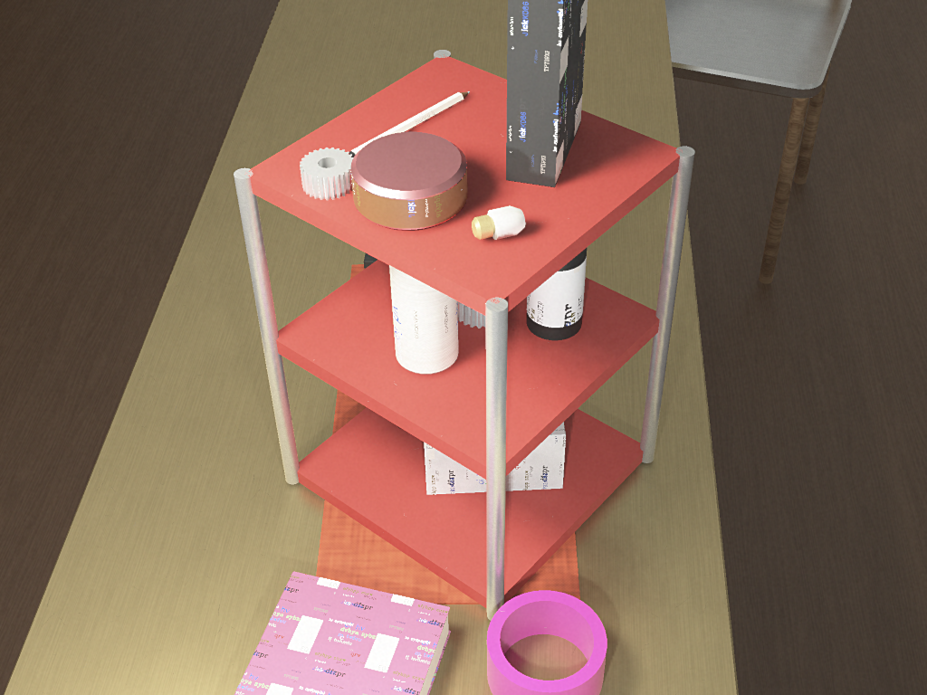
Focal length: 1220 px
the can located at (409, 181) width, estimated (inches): 3.2
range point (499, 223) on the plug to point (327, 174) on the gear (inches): 5.5
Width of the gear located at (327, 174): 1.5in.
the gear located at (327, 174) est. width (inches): 1.5
